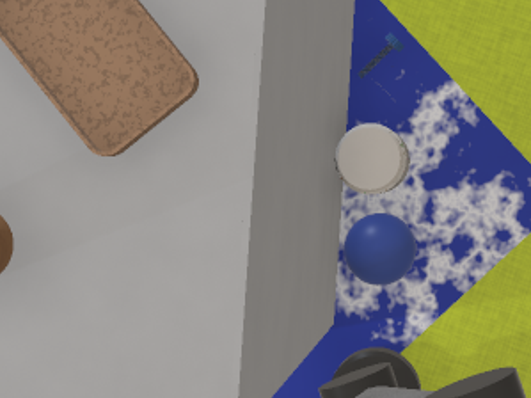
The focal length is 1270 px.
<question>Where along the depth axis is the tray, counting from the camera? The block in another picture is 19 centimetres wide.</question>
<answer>About 67.9 centimetres.</answer>
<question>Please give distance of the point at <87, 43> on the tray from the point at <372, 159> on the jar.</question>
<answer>About 44.4 centimetres.</answer>
